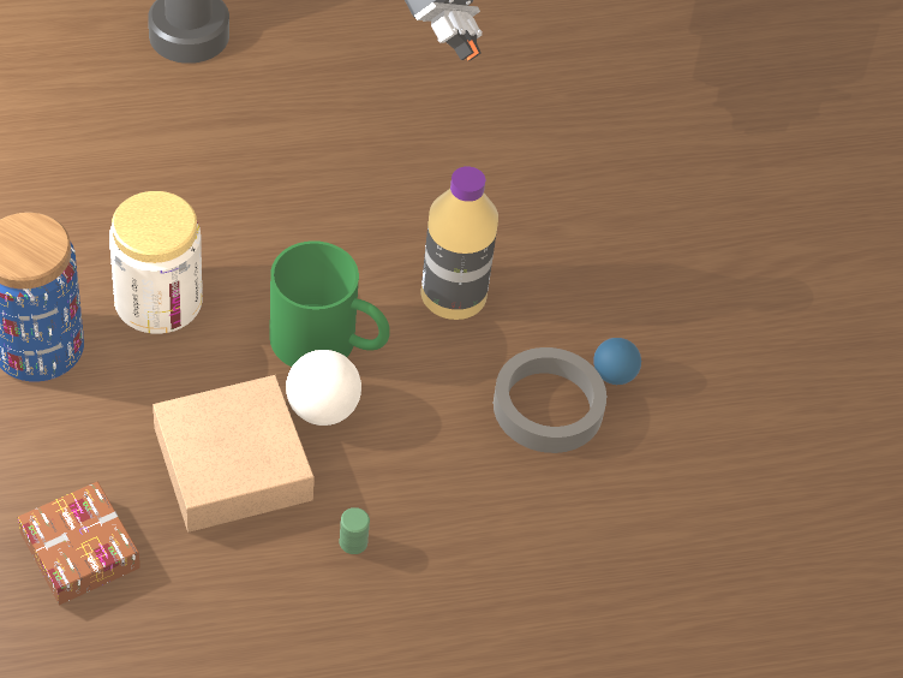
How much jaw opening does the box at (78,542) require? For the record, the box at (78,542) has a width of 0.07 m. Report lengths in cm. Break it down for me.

Physical span ≈ 7.0 cm (your figure)
There's nothing to calculate: the width is 7.0 cm.
